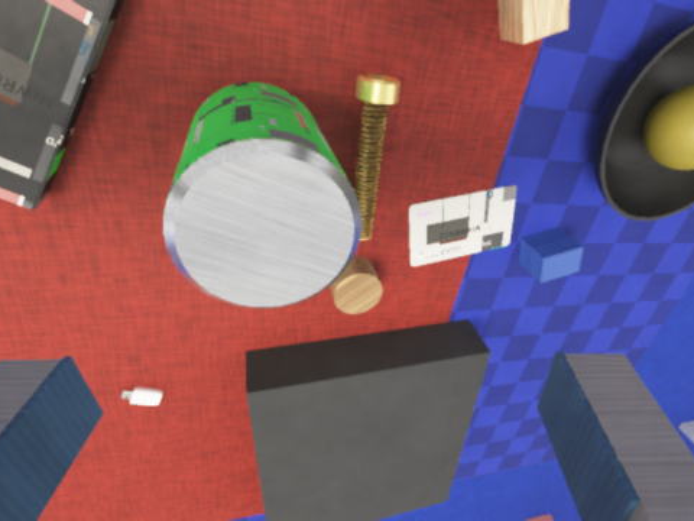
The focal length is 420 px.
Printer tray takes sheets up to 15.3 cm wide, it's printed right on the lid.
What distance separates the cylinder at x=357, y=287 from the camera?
About 29.4 cm.
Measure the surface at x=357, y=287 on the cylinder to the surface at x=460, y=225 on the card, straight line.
About 9.3 cm.
